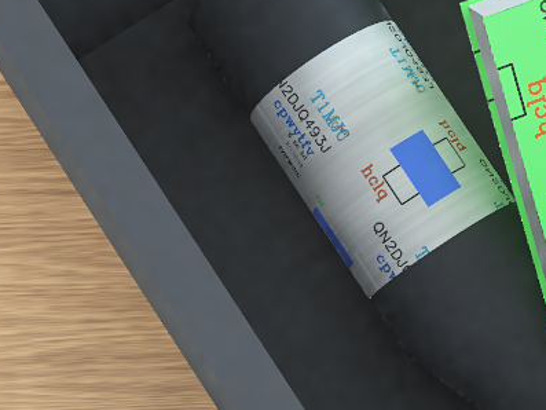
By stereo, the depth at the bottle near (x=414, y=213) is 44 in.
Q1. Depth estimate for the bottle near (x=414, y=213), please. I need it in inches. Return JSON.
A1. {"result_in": 44}

